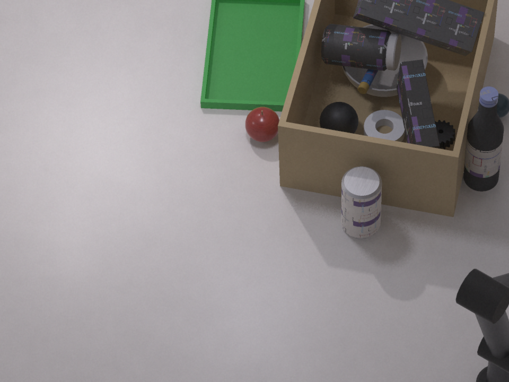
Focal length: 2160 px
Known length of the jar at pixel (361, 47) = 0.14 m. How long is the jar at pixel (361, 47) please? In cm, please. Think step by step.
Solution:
True size = 14.0 cm (as stated)
Answer: 14.0 cm
